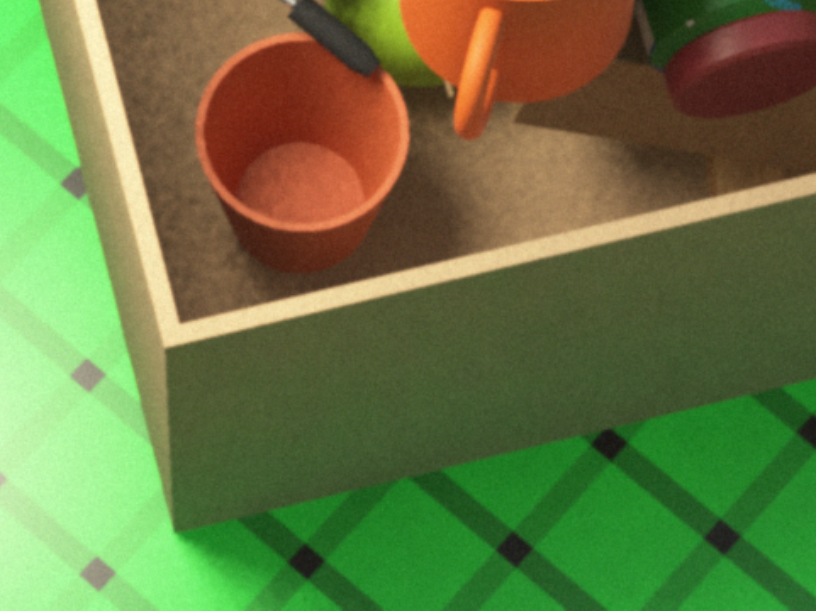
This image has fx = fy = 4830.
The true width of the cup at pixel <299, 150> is 0.08 m.
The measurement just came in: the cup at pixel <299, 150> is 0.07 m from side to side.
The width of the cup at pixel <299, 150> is 0.07 m.
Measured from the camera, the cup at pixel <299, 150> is 1.63 m away.
